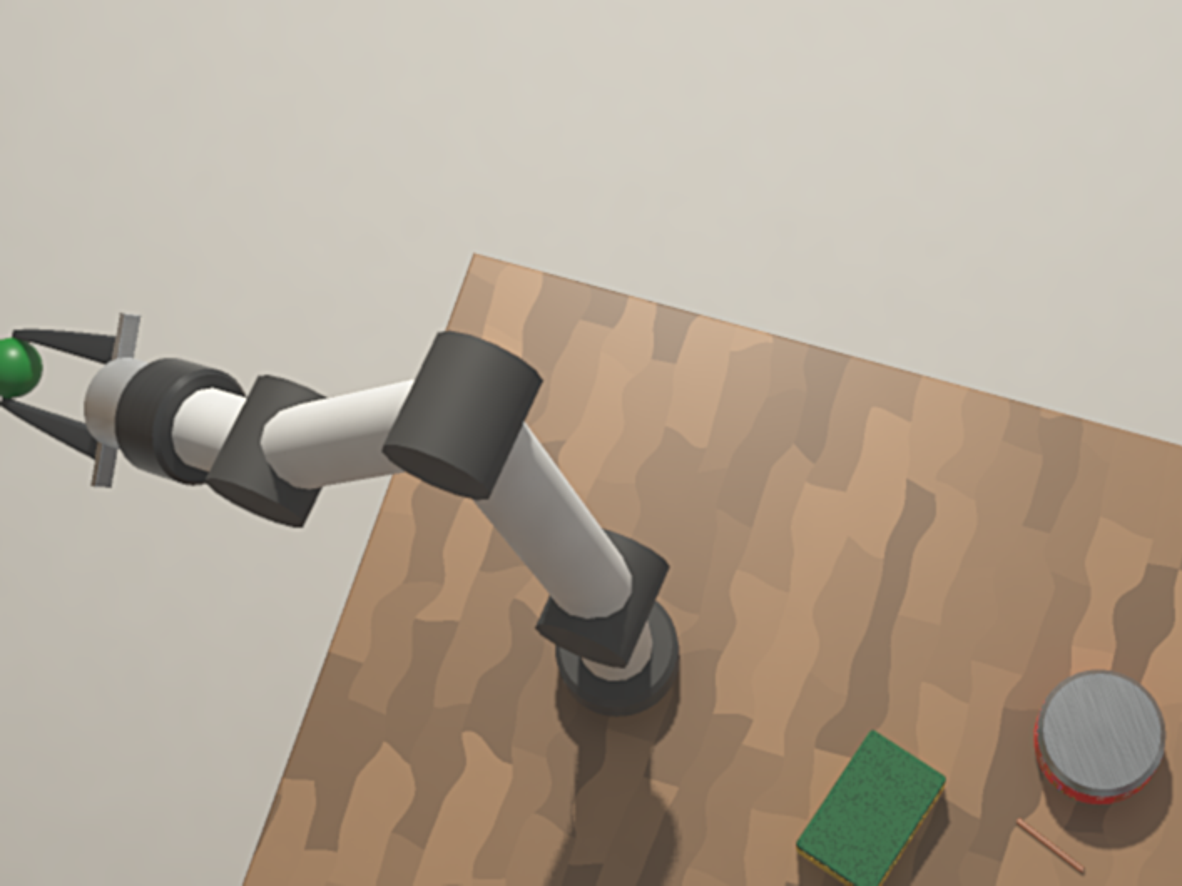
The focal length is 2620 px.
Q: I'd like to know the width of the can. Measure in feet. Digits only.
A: 0.3
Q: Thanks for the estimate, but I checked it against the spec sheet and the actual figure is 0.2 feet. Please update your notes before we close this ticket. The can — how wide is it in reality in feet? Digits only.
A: 0.2
